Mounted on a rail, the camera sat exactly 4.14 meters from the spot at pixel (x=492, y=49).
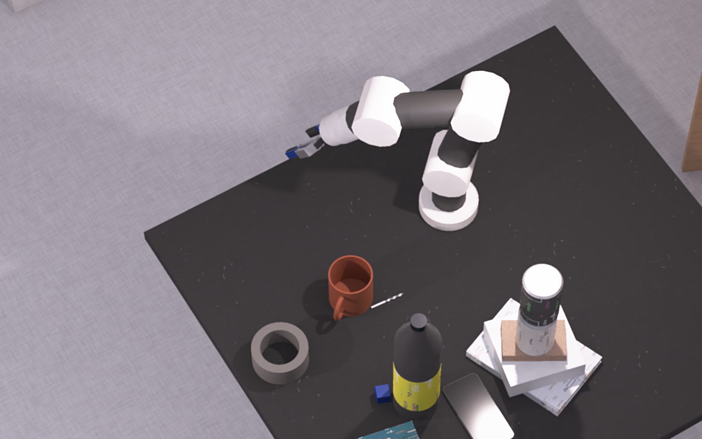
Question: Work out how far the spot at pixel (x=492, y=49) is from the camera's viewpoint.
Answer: Using the given value, 4.14 meters.

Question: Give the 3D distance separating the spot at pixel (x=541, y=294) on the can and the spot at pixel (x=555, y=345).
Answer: Straight line: 0.17 meters.

